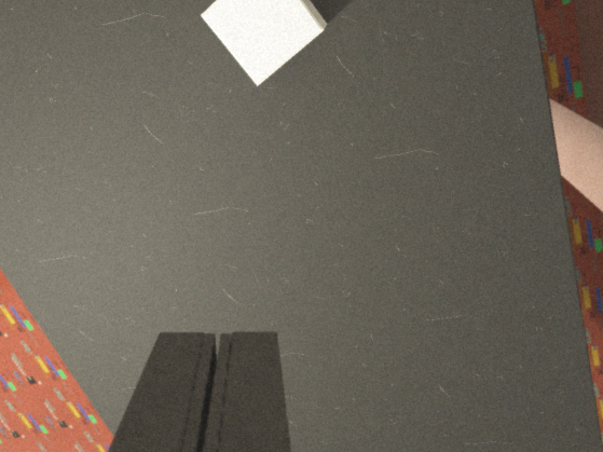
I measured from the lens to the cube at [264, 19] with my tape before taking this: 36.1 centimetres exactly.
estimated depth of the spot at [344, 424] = 61.2 centimetres
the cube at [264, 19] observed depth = 36.1 centimetres
